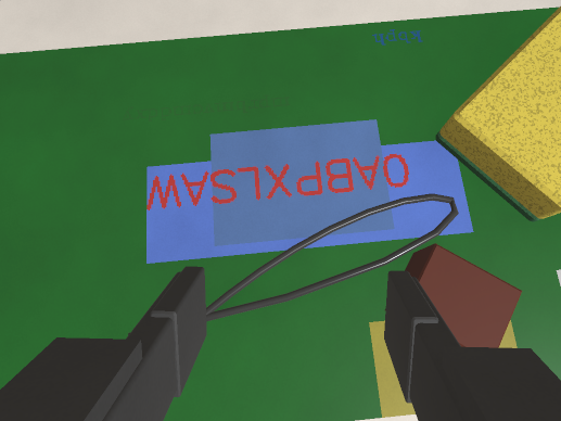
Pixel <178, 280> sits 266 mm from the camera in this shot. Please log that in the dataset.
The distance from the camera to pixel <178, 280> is 266 mm.
